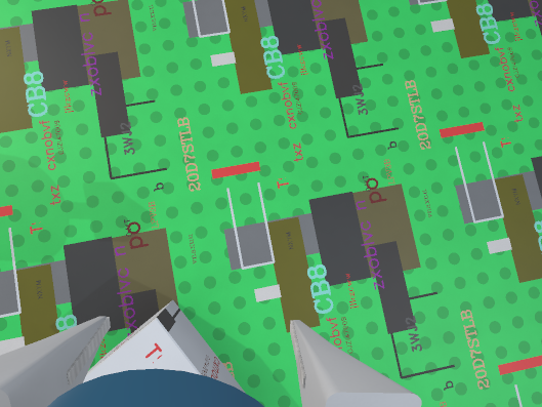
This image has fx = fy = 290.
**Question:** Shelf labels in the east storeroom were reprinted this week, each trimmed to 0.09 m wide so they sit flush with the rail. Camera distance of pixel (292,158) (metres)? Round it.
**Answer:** 0.23

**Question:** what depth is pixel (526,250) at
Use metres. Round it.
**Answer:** 0.25

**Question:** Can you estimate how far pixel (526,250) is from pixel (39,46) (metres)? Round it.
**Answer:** 0.42

